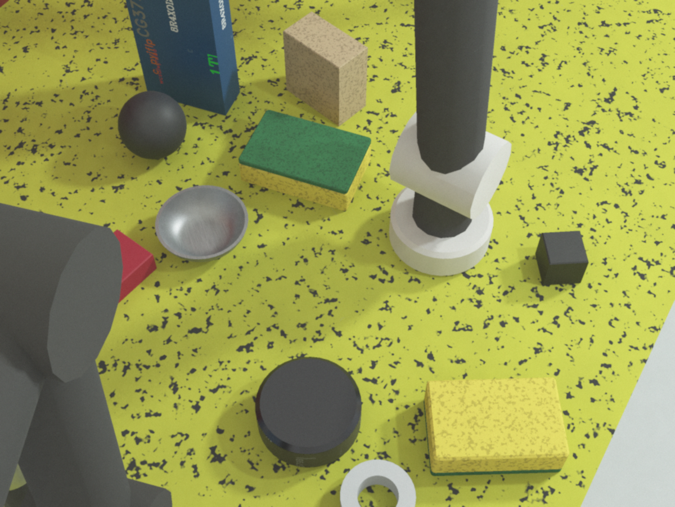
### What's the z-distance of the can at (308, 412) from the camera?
0.715 meters

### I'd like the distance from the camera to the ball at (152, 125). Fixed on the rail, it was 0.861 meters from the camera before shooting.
0.861 meters

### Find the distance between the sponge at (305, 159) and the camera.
0.869 meters

